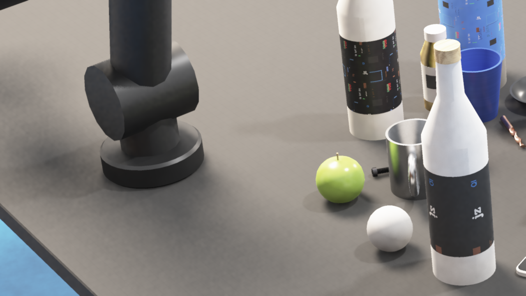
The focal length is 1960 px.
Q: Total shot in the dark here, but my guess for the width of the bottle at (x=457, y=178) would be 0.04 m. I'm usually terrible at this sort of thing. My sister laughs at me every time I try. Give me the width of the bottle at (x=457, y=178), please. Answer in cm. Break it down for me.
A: Distance: about 228.6 cm
Edge pixels: (423, 164), (488, 159)
Size in pixels = sqrt((488 - 423)^2 + (164 - 159)^2) = 65 px
Actual size = distance * size in pixels / focal length = 228.6 * 65 / 1960 = 7.6 cm
